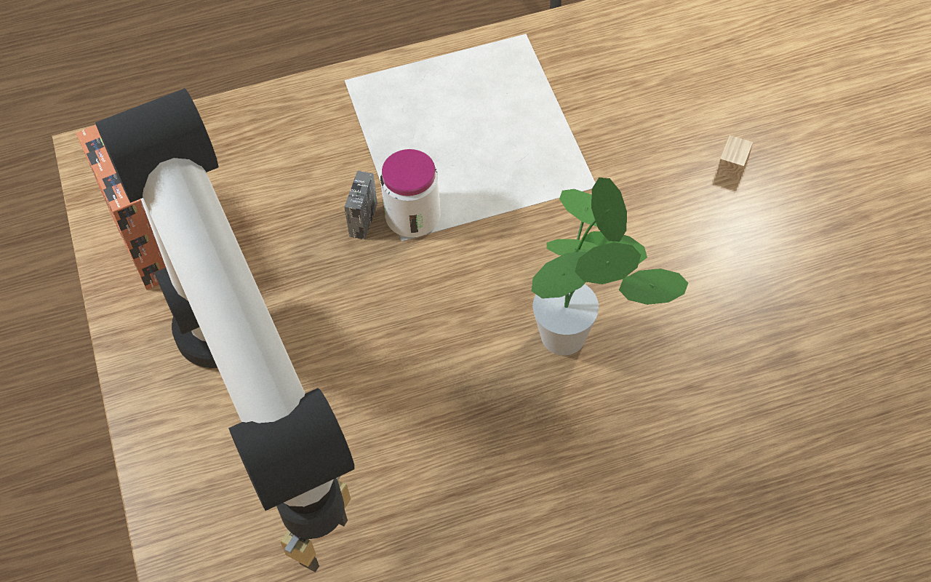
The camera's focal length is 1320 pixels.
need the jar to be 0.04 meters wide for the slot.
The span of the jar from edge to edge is 0.08 meters.
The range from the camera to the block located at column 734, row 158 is 2.09 meters.
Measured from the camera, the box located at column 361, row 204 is 2.01 meters away.
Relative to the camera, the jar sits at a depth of 1.97 meters.
